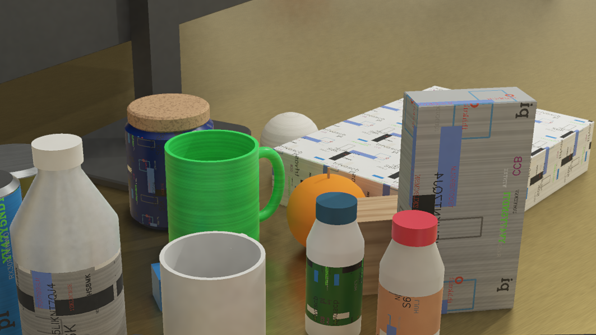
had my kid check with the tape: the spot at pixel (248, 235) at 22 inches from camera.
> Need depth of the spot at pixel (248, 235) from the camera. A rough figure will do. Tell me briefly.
The camera is 22 inches from the spot at pixel (248, 235).
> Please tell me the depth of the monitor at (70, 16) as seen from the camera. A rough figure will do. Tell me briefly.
Depth: 25 inches.
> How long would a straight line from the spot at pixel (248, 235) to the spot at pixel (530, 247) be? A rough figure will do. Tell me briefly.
It comes to 8 inches.
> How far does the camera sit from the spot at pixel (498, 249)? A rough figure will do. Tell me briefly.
20 inches from the camera.
